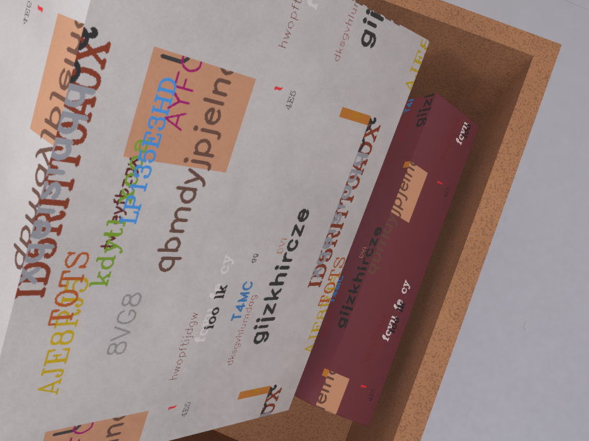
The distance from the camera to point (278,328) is 0.291 m.
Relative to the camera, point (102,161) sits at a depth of 0.192 m.
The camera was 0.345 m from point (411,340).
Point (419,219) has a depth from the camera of 0.332 m.
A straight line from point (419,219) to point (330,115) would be 0.11 m long.
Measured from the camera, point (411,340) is 0.345 m away.
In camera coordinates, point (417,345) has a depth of 0.322 m.
